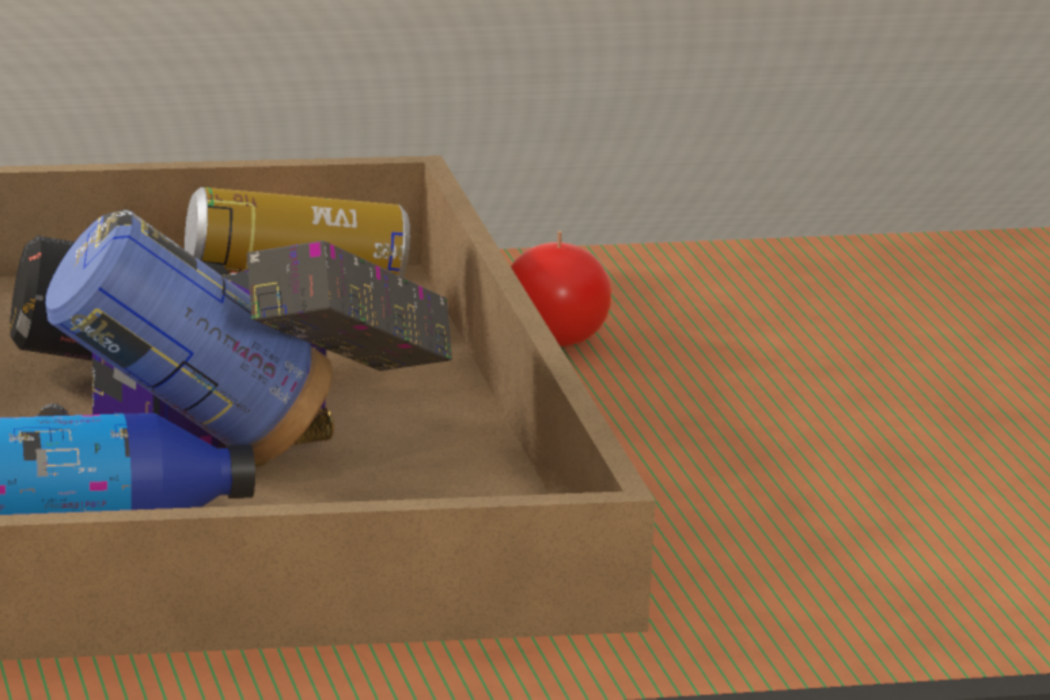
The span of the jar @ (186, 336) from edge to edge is 0.07 metres.
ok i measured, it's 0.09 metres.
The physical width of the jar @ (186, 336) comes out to 0.09 metres.
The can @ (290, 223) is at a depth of 2.95 metres.
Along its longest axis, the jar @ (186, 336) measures 0.2 metres.
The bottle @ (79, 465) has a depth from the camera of 2.6 metres.
